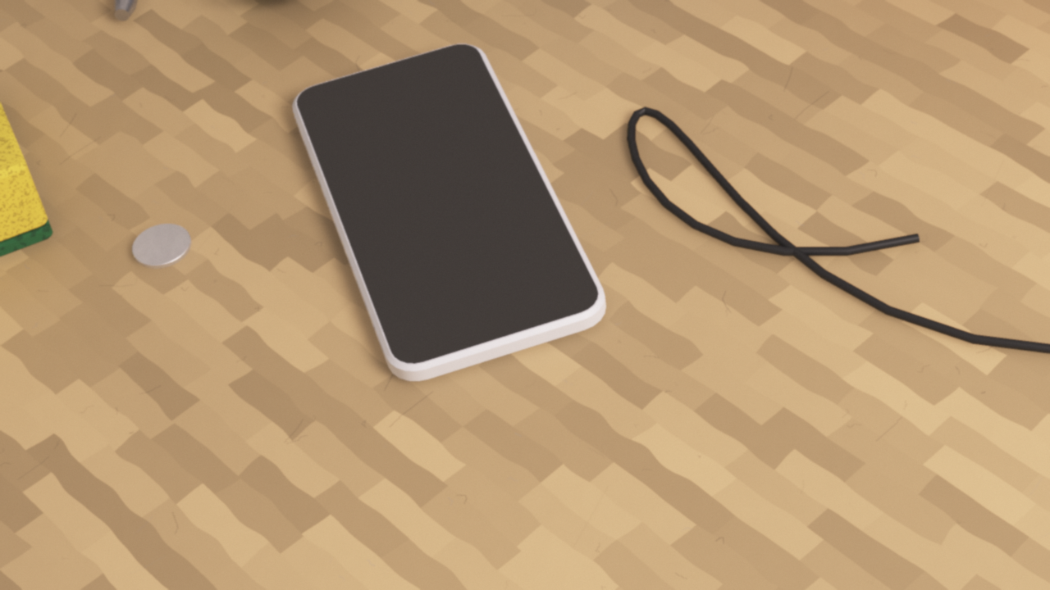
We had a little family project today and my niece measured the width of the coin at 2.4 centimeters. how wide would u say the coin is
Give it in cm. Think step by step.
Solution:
Actual size = 2.4 cm, as given
There's nothing to calculate: the width is 2.4 cm.
